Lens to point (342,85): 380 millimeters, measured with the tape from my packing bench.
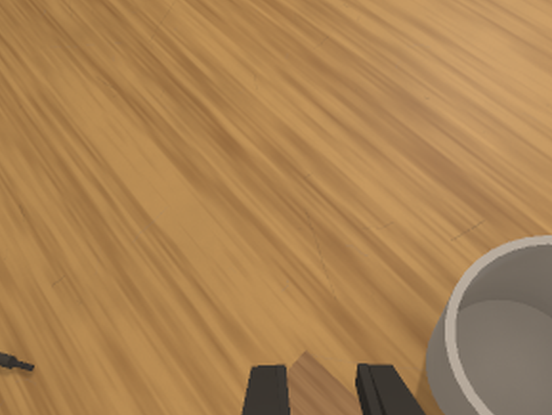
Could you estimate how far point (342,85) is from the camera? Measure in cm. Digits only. 38
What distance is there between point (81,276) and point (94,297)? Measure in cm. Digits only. 2.1
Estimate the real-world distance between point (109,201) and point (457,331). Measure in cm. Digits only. 25.9
